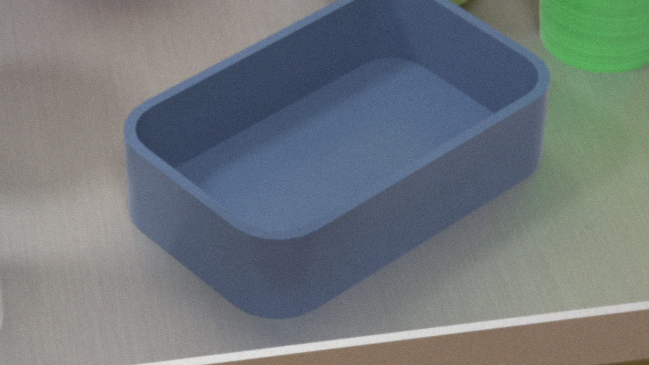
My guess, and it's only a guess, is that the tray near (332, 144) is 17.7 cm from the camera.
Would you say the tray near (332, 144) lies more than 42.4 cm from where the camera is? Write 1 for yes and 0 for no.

1

